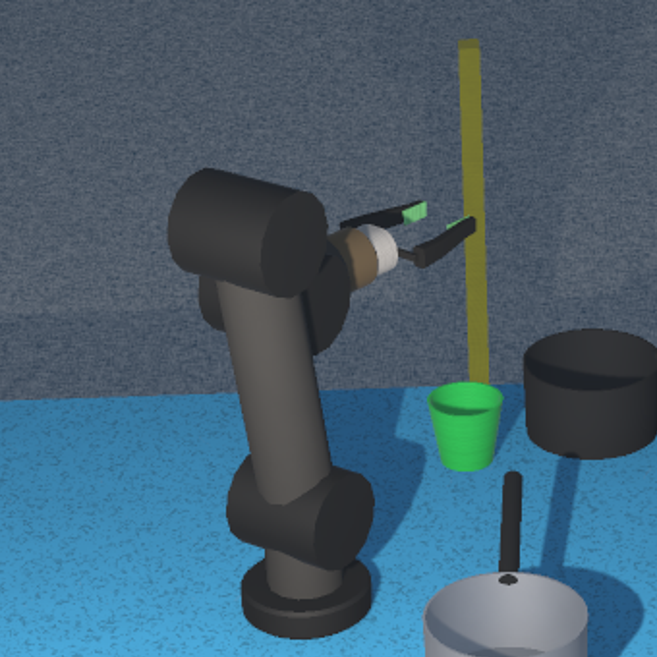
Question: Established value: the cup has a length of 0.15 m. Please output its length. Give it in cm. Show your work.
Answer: True size = 15.0 cm (given)
There's nothing to calculate: the length is 15.0 cm.
